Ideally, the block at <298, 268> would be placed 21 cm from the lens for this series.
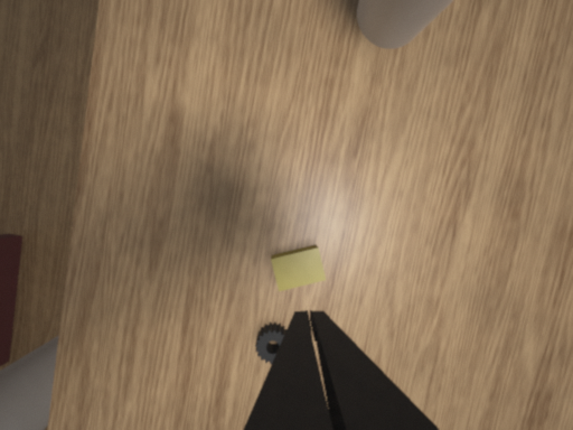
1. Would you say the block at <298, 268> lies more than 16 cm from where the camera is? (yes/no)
yes
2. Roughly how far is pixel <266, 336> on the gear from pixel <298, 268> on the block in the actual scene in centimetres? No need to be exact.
about 7 cm
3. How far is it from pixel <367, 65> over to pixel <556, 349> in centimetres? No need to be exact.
about 35 cm
